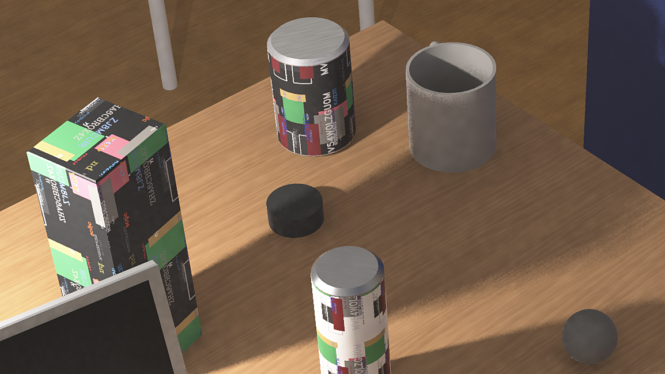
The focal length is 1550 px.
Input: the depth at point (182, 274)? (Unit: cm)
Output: 120.6 centimeters.
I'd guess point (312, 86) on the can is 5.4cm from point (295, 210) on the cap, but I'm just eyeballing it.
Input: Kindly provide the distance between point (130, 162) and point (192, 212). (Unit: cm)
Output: 28.1 centimeters.
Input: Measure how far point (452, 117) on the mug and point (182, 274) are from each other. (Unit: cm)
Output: 29.7 centimeters.
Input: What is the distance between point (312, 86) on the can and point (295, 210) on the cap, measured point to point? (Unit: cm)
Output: 11.5 centimeters.
